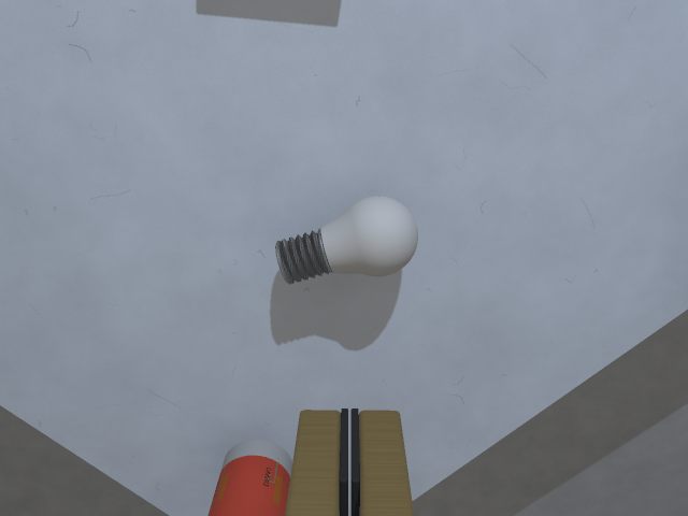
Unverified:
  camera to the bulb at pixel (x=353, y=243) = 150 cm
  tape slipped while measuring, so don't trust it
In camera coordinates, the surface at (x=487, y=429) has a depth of 34.1 cm.
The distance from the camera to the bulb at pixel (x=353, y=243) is 24.7 cm.
